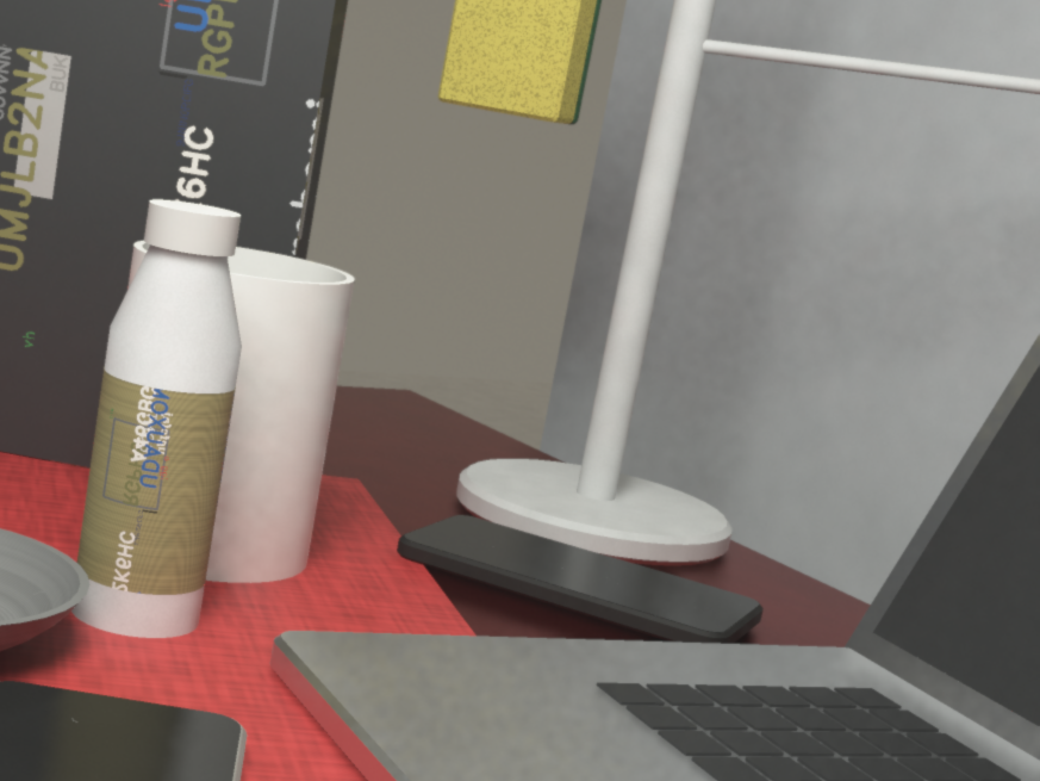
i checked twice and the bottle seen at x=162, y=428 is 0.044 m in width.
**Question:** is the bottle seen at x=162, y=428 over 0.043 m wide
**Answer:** Yes

